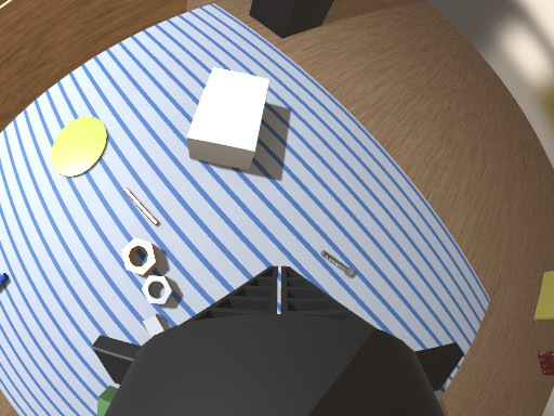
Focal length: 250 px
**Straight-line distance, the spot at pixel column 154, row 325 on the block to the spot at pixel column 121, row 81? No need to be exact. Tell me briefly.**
About 37 cm apart.

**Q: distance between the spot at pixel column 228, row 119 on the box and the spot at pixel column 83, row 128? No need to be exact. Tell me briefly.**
23 cm

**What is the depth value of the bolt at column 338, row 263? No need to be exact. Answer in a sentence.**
It's 33 cm away.

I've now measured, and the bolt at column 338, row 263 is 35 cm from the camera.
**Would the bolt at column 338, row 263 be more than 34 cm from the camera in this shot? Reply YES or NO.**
YES

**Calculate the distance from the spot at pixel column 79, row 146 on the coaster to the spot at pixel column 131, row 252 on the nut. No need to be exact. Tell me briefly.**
Straight line: 20 cm.

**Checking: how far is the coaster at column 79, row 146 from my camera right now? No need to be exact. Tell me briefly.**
Depth: 30 cm.

